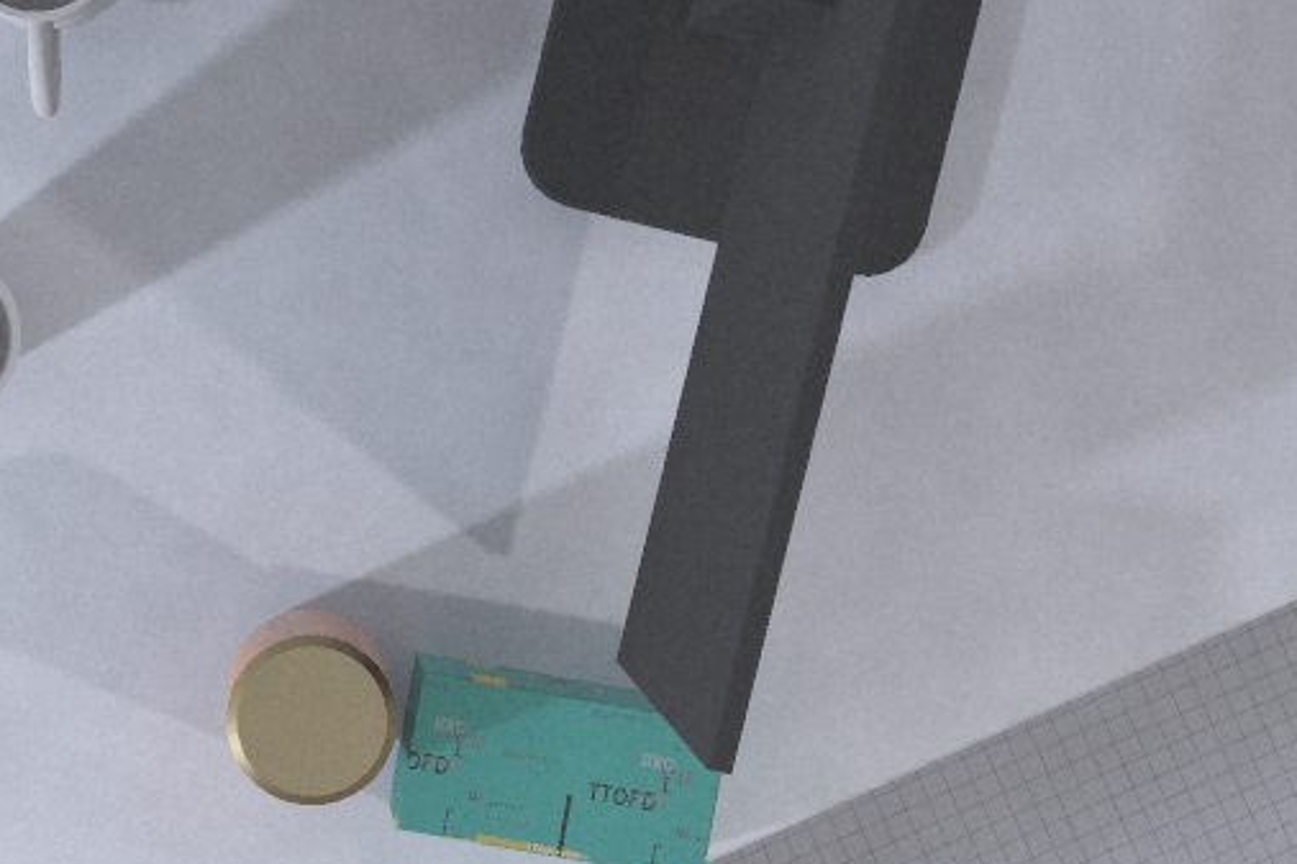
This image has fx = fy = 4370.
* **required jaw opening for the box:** 0.2 feet.
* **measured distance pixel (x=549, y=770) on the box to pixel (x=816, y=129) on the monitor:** 1.1 feet.
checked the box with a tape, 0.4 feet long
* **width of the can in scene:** 0.2 feet.
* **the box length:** 0.4 feet.
